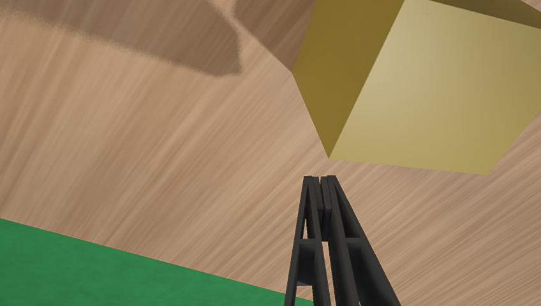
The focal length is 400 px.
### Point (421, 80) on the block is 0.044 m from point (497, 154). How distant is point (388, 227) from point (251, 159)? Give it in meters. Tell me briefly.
0.098 m

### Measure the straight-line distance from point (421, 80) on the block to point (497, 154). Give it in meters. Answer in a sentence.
It comes to 0.044 m.

